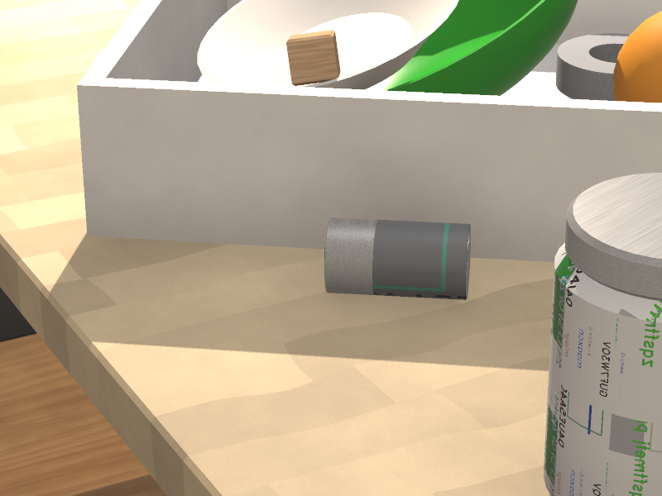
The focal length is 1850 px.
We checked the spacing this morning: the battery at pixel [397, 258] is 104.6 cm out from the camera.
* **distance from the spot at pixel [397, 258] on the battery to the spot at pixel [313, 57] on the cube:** 20 cm
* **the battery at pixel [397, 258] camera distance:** 104.6 cm
